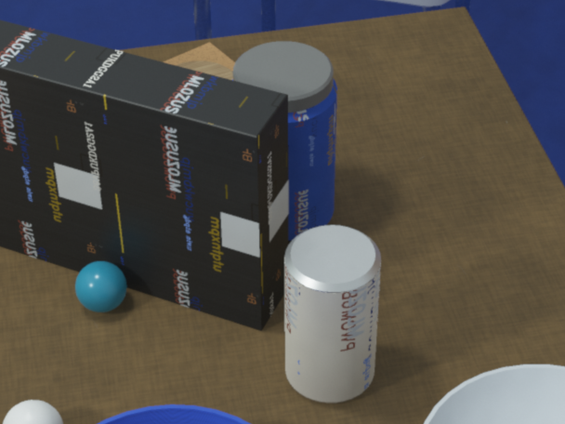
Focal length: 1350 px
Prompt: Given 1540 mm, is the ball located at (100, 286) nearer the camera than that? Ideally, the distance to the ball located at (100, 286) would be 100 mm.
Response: yes

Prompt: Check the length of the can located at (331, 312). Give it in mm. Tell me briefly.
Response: 132 mm.

